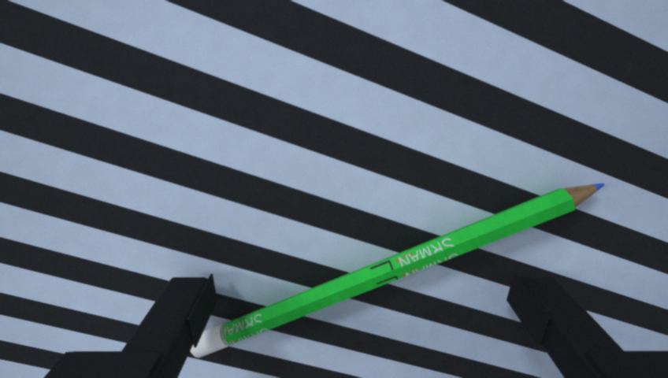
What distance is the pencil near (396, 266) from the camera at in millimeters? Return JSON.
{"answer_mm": 106}
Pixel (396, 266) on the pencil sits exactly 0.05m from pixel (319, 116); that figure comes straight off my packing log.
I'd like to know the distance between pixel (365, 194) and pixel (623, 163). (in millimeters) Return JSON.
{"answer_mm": 75}
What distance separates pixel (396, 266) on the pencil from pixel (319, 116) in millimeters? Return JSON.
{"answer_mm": 50}
